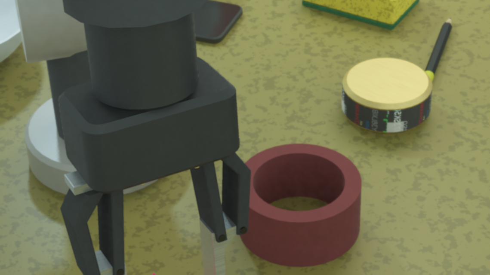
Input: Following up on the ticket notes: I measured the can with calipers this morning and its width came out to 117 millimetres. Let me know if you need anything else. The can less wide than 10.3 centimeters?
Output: no
